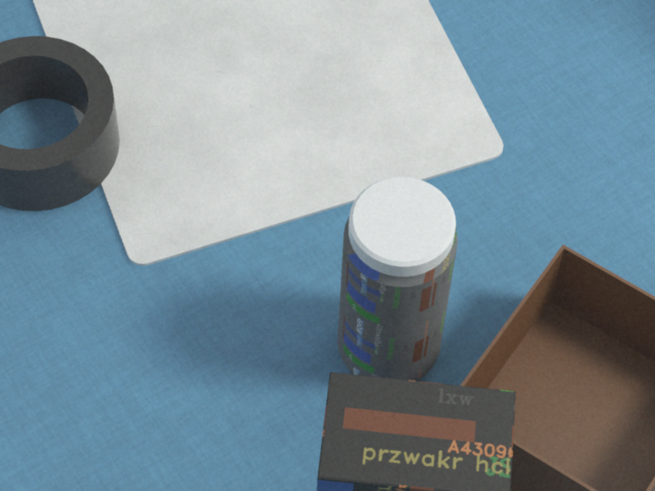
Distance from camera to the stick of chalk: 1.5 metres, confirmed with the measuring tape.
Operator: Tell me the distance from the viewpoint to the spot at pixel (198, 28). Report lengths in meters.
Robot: 1.223
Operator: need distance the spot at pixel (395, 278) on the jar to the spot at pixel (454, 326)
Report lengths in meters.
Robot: 0.148
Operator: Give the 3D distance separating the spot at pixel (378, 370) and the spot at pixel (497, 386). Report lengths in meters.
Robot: 0.079
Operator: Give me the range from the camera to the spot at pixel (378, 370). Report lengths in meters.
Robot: 1.056
